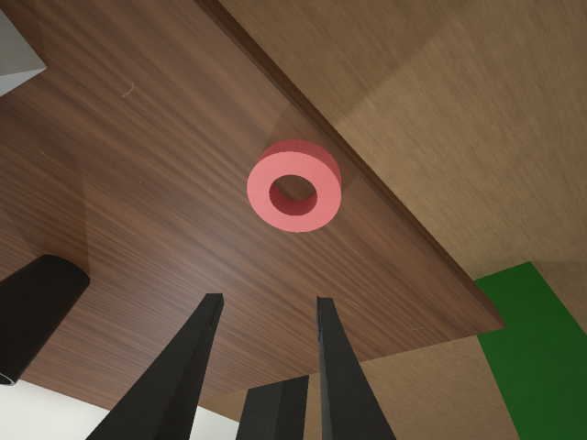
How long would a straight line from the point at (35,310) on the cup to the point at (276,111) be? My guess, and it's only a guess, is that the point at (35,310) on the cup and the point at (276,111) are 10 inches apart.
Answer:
Just about 12 inches.
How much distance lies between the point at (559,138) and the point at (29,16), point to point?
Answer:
I'd say 54.7 inches.
